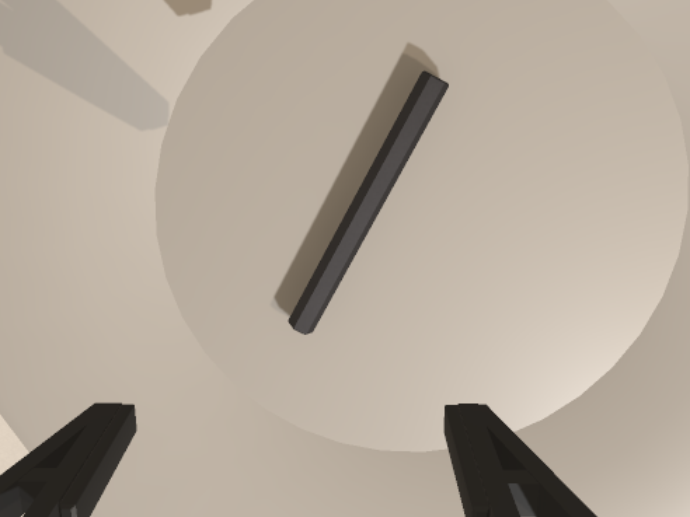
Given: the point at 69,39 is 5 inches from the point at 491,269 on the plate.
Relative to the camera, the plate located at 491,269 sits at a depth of 8 inches.
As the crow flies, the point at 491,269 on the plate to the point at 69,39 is 5 inches.
